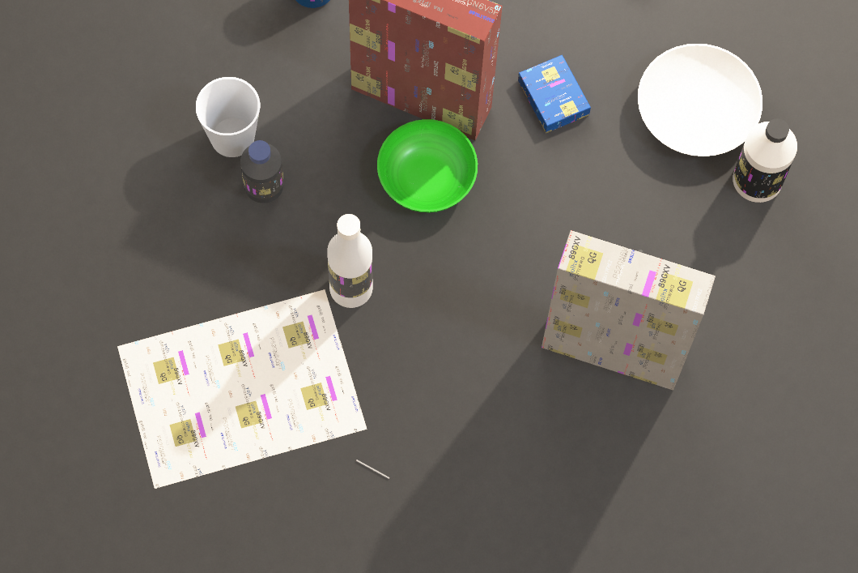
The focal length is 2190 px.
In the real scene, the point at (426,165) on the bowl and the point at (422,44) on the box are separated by 0.24 metres, point to point.
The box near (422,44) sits 2.92 metres from the camera.
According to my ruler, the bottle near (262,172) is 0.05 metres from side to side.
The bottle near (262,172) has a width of 0.05 metres.
